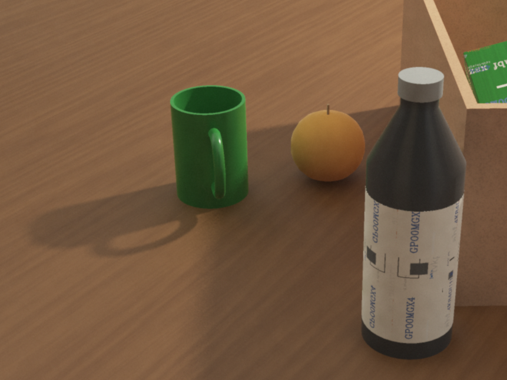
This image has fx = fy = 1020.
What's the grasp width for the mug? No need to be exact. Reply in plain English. The width of the mug is 0.07 meters.
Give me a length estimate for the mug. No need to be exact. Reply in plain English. Along its longest axis, the mug measures 0.12 meters.
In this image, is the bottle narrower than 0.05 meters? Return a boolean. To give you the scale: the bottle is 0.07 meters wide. false
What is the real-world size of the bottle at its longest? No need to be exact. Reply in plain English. The longest visible dimension of the bottle is 0.22 meters.
